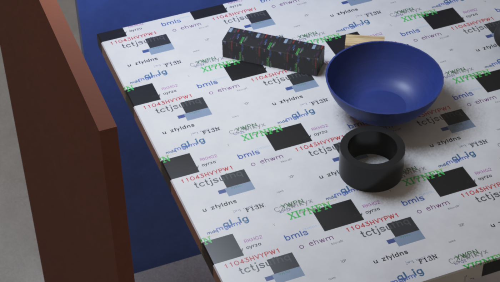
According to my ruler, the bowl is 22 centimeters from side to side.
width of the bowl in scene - 22 centimeters.
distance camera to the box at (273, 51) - 241 centimeters.
